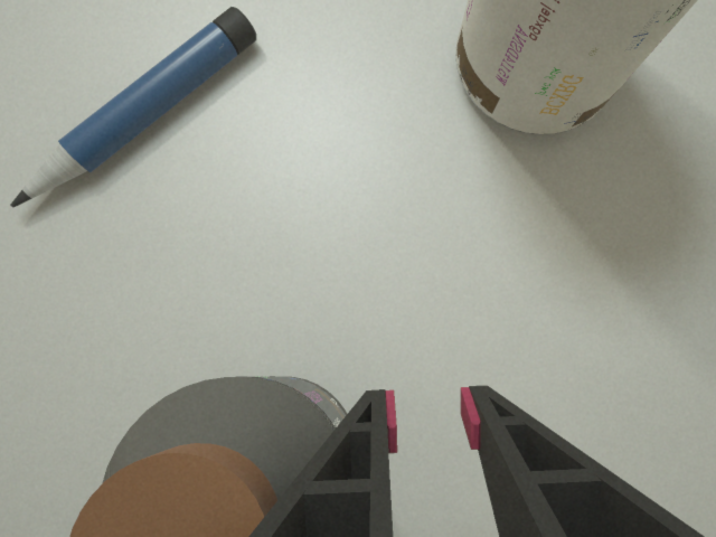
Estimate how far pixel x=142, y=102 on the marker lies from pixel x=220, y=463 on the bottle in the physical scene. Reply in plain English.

Measured in 3D, the distance from pixel x=220, y=463 on the bottle to pixel x=142, y=102 on the marker is 16.3cm.

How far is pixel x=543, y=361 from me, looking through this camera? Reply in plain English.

The camera sees pixel x=543, y=361 at a depth of 20.6cm.

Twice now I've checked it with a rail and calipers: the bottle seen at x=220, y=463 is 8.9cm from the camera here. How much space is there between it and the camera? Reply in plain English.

The bottle seen at x=220, y=463 has a depth from the camera of 8.9cm.

